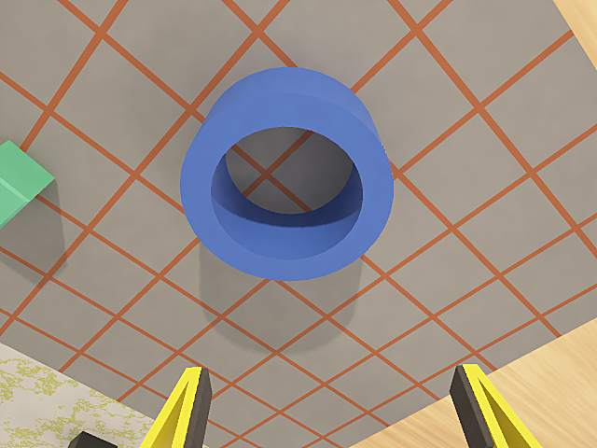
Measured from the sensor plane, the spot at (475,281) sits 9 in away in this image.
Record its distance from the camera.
9 in
